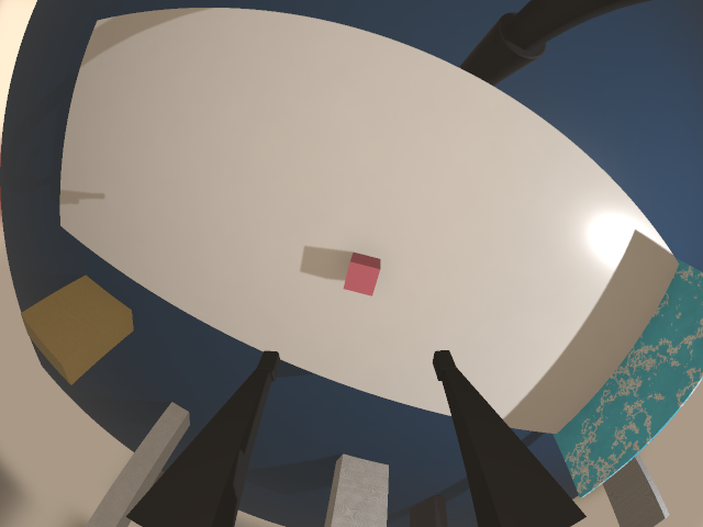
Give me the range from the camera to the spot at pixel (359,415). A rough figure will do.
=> Measured from the camera, the spot at pixel (359,415) is 57 inches away.
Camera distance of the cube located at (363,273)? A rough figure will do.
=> Relative to the camera, the cube located at (363,273) sits at a depth of 16 inches.
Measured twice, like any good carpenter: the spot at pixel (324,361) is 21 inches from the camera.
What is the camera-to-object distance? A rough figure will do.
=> In camera coordinates, the spot at pixel (324,361) has a depth of 21 inches.
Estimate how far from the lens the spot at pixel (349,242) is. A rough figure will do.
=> The spot at pixel (349,242) has a depth from the camera of 17 inches.
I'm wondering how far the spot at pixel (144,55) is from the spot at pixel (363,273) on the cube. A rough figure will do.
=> The 3D distance between the spot at pixel (363,273) on the cube and the spot at pixel (144,55) comes to 25 inches.
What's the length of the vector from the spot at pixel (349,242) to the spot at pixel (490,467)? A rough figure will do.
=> The Euclidean distance from the spot at pixel (349,242) to the spot at pixel (490,467) measures 15 inches.
